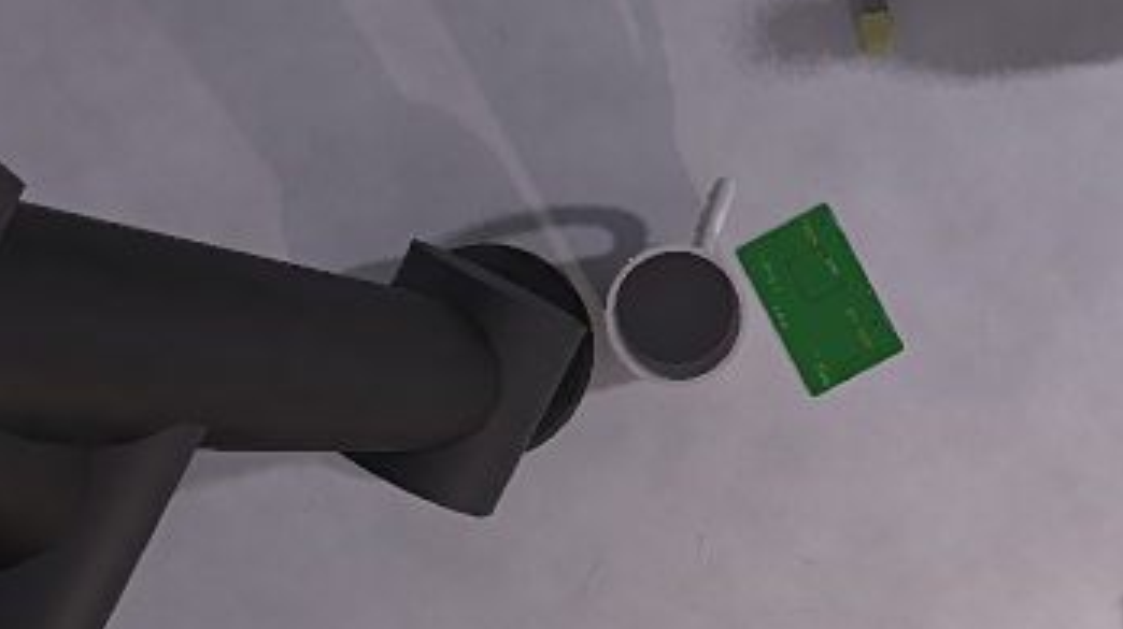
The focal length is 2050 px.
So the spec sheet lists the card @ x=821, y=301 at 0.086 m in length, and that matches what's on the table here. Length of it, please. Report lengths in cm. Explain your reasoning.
Actual size = 8.6 cm (as stated)
So the length is 8.6 cm.
